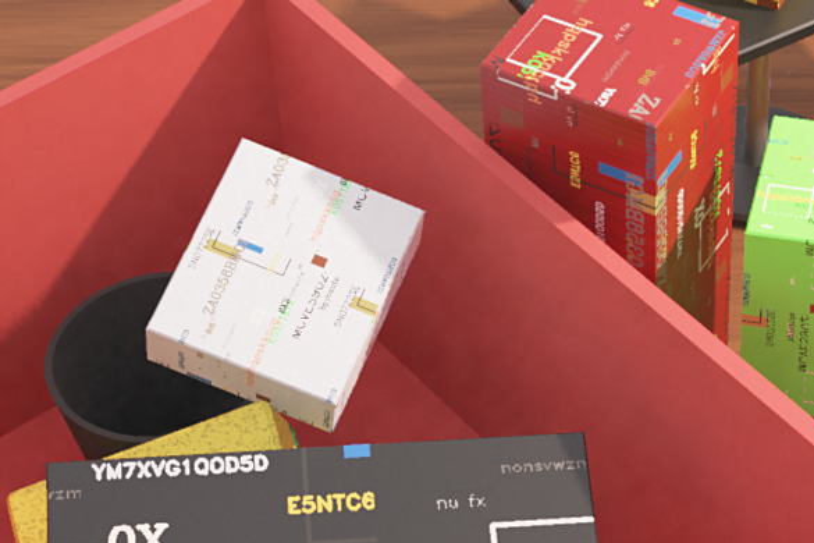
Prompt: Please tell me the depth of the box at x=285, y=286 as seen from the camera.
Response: Approx. 96.7 cm.

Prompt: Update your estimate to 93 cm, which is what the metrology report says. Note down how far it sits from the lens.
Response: 93 cm.

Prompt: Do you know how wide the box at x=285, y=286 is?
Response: Approx. 7.4 cm.

